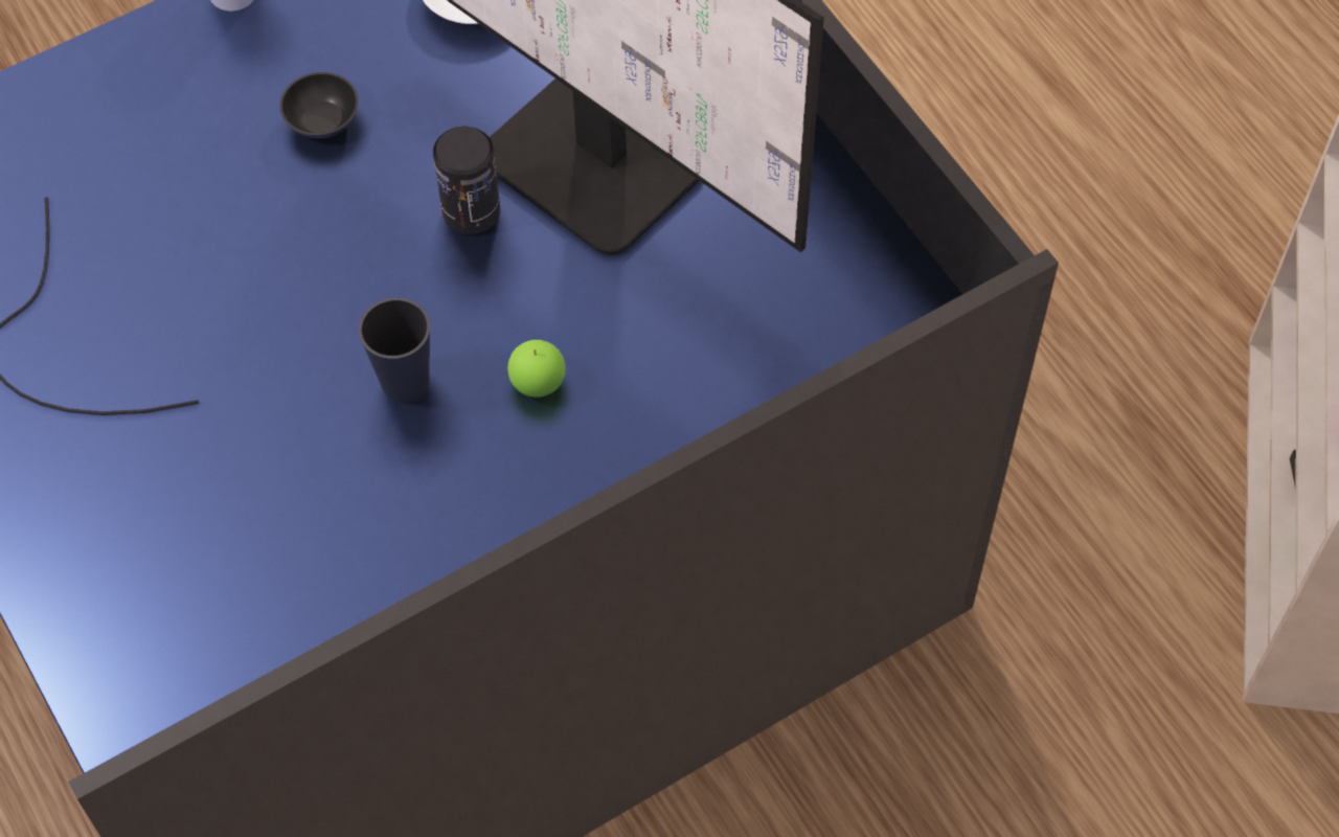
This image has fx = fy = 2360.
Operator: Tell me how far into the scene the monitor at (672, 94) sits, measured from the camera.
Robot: 2.45 meters
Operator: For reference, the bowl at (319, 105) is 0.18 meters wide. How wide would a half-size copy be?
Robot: 0.09 meters
